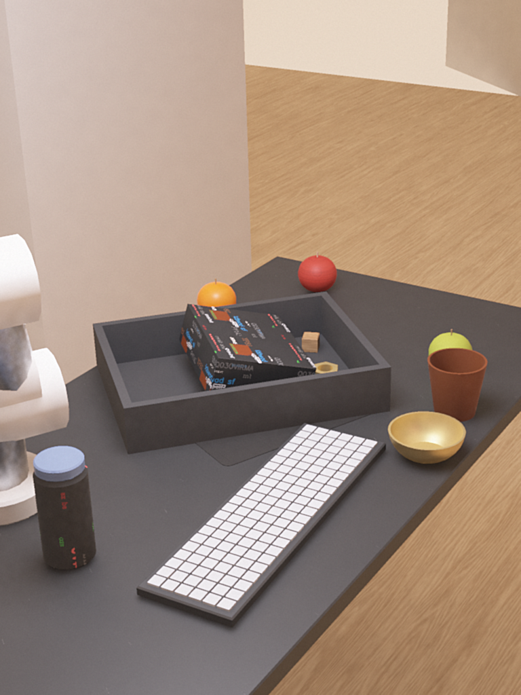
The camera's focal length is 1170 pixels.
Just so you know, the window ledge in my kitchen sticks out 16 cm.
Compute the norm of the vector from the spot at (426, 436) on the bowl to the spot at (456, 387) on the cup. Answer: 9 cm
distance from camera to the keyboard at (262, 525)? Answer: 147 cm
